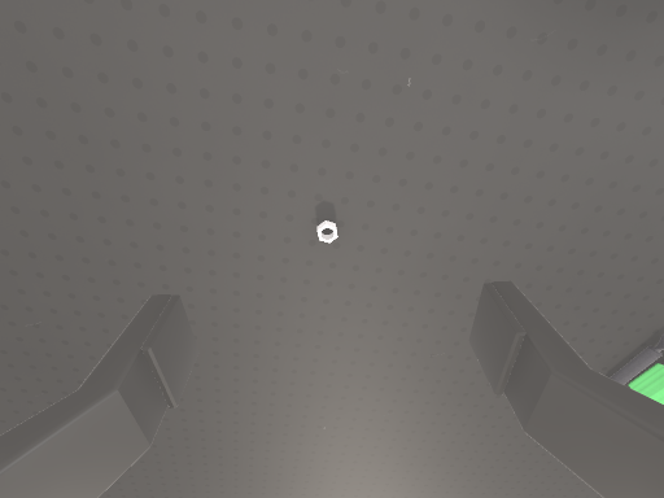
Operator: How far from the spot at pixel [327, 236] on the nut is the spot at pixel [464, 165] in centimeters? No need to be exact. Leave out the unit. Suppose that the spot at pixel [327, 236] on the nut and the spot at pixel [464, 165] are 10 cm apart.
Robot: 10
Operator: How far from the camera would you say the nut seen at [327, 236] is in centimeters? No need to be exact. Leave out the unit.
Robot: 23
